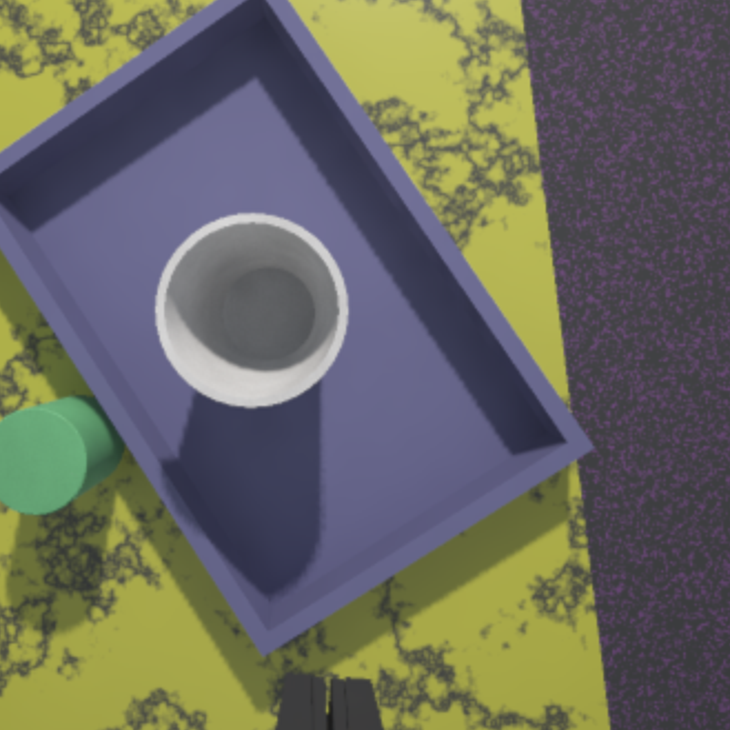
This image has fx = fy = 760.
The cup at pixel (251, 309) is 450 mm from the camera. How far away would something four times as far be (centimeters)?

180

